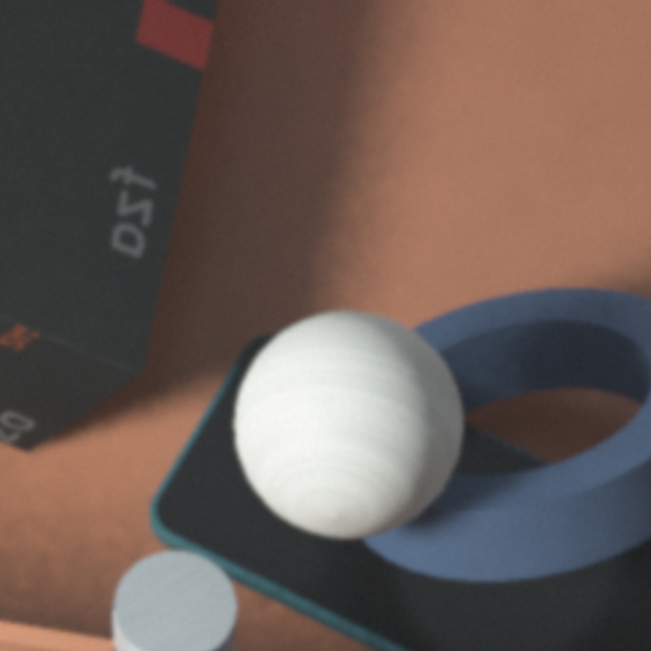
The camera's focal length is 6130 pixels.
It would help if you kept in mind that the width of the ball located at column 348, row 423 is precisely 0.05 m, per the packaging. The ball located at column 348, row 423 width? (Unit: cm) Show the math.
Physical size = 5.0 cm (your figure)
So the width is 5.0 cm.
